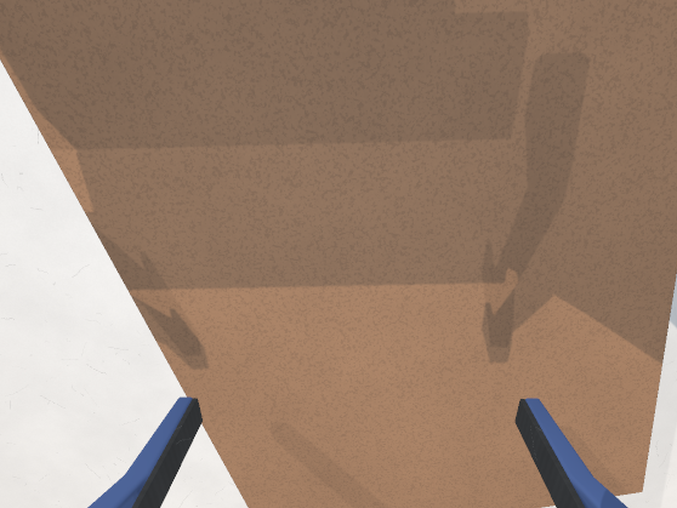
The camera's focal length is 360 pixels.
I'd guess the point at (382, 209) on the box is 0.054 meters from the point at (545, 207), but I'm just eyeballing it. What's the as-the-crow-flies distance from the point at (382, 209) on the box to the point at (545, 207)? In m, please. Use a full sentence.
The Euclidean distance from the point at (382, 209) on the box to the point at (545, 207) measures 0.048 meters.
